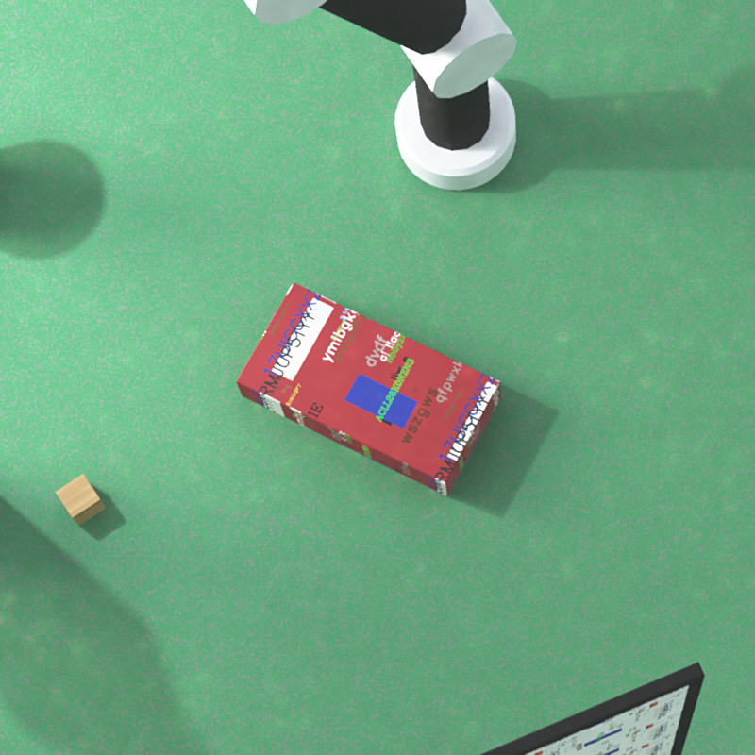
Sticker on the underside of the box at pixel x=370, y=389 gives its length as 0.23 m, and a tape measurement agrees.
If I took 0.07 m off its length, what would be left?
0.16 m

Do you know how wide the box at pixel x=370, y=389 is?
0.12 m

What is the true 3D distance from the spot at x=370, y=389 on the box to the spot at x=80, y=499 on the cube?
0.29 m

